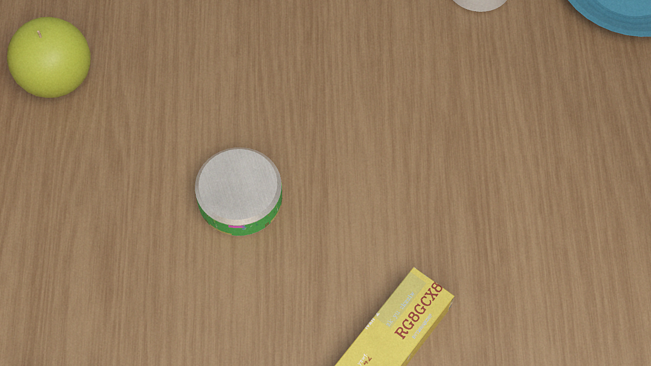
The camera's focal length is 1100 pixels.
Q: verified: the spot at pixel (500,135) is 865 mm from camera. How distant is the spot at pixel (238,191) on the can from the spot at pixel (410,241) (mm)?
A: Roughly 134 mm.
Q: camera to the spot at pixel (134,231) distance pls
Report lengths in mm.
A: Roughly 828 mm.
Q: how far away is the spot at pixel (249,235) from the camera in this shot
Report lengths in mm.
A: Roughly 827 mm.
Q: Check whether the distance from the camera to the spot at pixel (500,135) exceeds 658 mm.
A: Yes.
